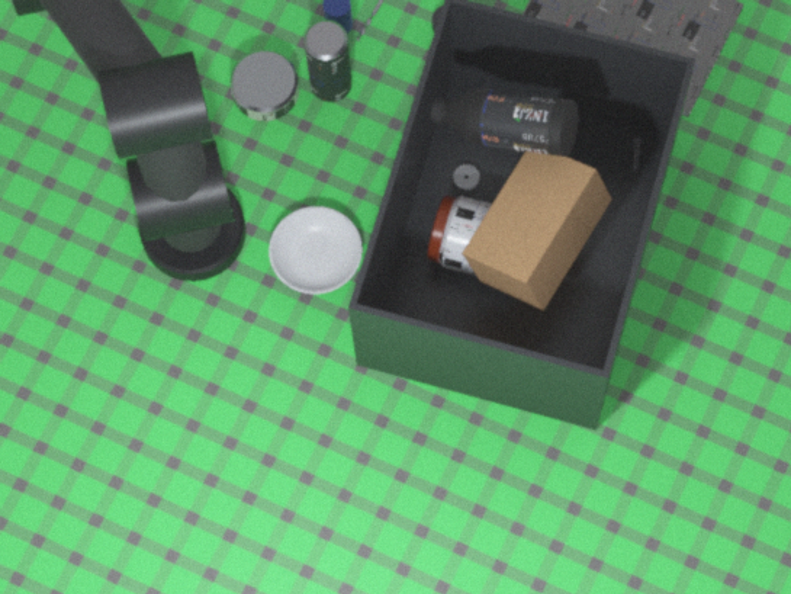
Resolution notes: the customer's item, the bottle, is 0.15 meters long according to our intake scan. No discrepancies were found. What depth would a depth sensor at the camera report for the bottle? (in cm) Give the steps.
Real size = 15.0 cm (given)
Edge pixels: (431, 109), (576, 129)
Size in pixels = √((576 − 431)² + (129 − 109)²) = 146 px
Focal length ≈ 2210 px
Distance from the camera = focal length × real size / size in pixels = 2210 × 15.0 / 146 = 227.1 cm
